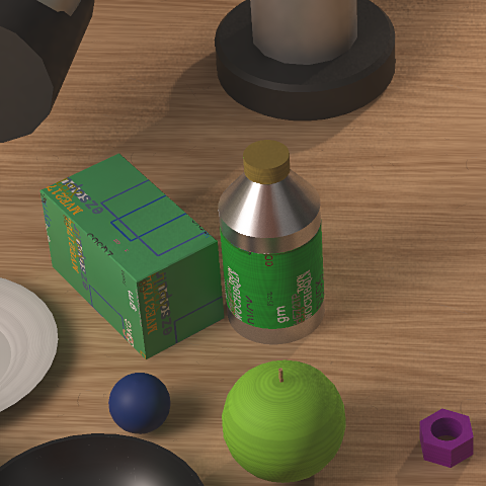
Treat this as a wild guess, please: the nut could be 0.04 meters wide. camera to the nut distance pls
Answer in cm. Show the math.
True size ≈ 3.4 cm
Edge pixels: (420, 438), (473, 438)
Size in the image = 473 - 420 = 53 px
Focal length ≈ 2000 px
Distance = focal length * true size / size in the image = 2000 * 3.4 / 53 = 128.3 cm
